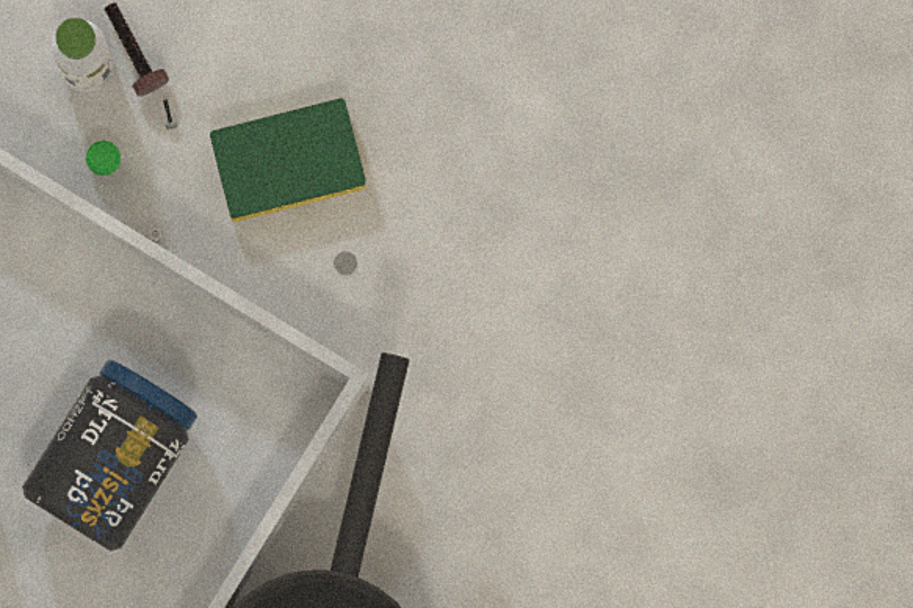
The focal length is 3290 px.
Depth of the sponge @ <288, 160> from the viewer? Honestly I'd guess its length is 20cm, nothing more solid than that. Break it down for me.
Real size ~ 10.9 cm
Edges: (221, 176), (356, 143)
Size in pixels = sqrt((356 - 221)**2 + (176 - 143)**2) = 139 px
Distance = focal length * real size / size in pixels = 3290 * 10.9 / 139 = 258.0 cm
